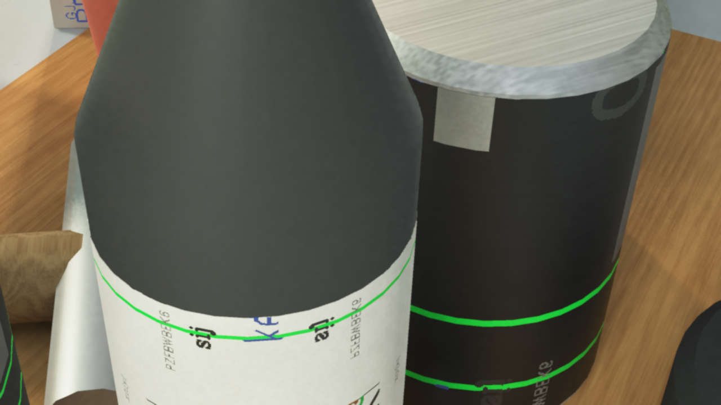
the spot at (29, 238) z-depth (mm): 304
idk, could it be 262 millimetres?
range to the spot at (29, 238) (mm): 304
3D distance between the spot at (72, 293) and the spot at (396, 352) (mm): 121
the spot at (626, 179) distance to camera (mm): 250
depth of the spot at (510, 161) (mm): 229
